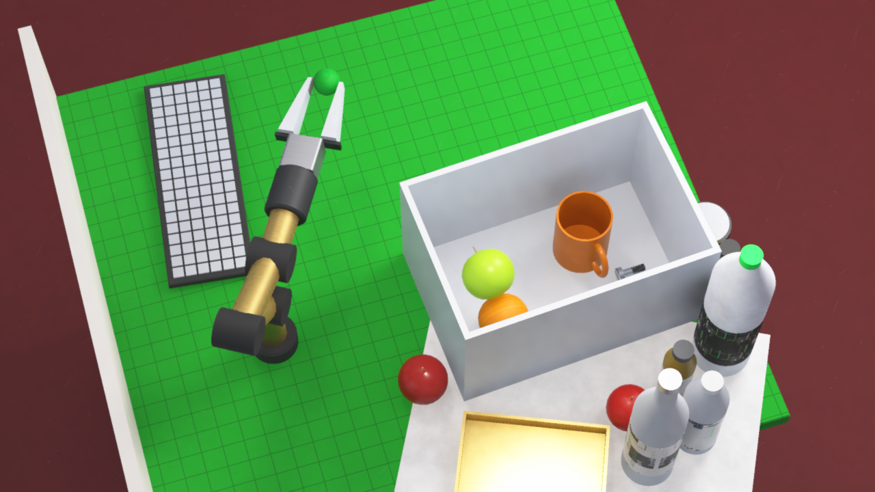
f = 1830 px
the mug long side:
0.12m
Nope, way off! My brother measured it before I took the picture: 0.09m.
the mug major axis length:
0.09m
